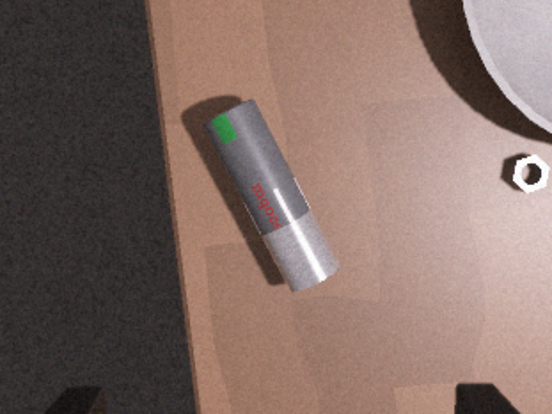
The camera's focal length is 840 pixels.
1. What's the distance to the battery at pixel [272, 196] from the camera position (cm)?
Roughly 29.9 cm
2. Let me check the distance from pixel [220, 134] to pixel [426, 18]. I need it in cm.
Roughly 9.1 cm
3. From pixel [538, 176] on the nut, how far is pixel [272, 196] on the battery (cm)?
Roughly 10.4 cm
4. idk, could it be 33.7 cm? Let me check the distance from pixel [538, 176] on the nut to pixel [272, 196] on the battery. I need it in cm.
Roughly 10.4 cm
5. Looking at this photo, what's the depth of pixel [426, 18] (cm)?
Roughly 31.7 cm
